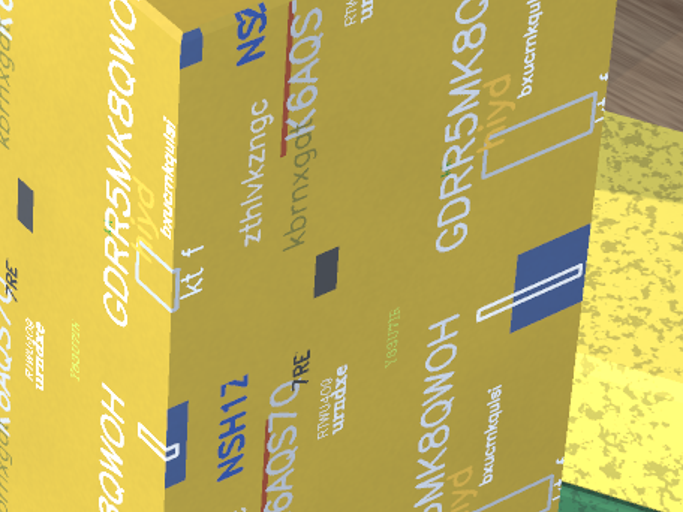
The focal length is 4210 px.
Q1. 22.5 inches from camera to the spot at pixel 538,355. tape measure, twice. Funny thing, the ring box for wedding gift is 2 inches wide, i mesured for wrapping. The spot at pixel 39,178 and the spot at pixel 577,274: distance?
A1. 3.1 inches.

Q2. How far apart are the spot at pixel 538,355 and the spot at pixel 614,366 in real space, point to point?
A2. 7.4 inches.

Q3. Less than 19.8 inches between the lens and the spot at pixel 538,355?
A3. No.

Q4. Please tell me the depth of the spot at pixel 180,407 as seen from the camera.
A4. 20.9 inches.

